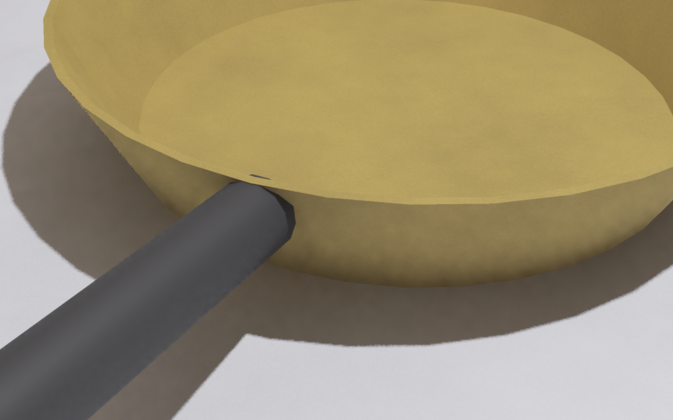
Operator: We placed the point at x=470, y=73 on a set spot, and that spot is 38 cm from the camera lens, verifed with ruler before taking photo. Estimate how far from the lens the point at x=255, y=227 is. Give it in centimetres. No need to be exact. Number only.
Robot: 25
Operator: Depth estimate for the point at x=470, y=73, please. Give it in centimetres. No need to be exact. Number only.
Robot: 38
